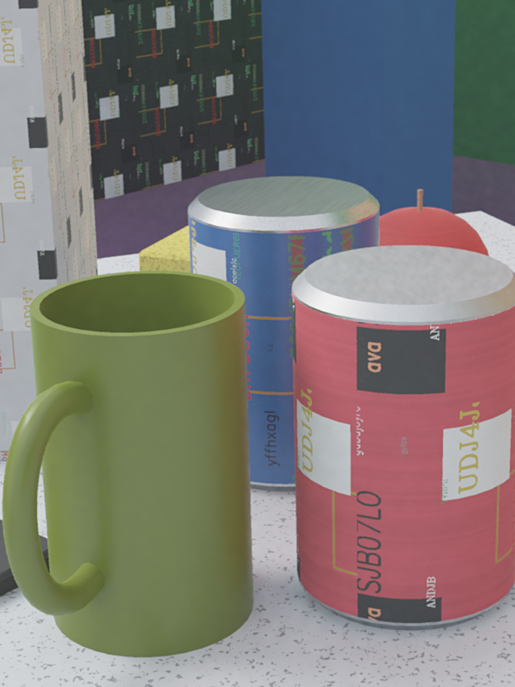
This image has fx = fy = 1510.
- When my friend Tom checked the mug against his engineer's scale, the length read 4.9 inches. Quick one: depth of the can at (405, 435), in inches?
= 18.1
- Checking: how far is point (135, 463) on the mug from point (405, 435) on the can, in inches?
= 3.2
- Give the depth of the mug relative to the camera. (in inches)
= 17.8
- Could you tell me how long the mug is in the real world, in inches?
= 4.9
